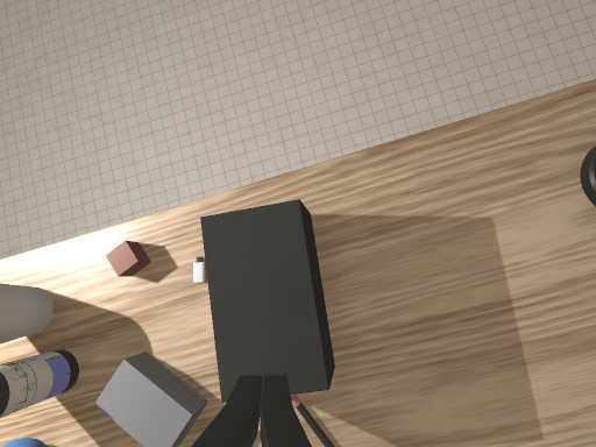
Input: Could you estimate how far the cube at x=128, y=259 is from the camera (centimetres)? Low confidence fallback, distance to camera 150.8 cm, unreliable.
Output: Approx. 46.2 cm
